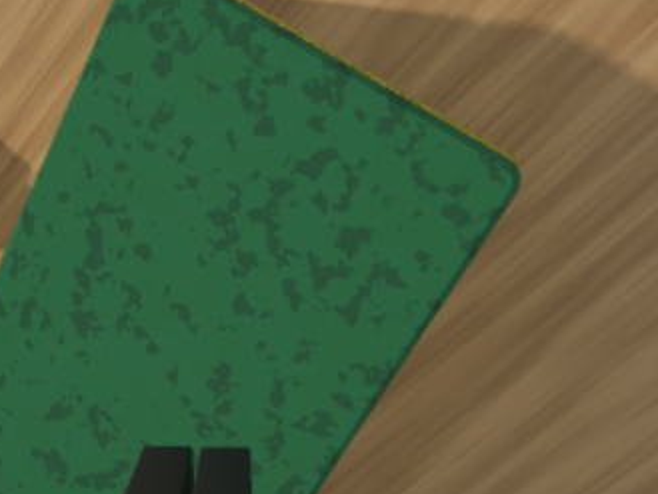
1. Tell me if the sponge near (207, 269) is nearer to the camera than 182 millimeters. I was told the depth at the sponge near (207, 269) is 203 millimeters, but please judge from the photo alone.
yes
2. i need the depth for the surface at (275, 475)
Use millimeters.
113 millimeters
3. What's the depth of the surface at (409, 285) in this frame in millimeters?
104 millimeters
